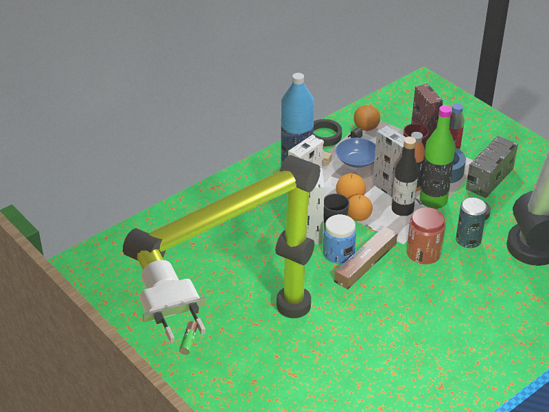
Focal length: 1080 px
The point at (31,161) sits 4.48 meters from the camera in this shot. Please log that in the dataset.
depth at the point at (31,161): 4.48 meters
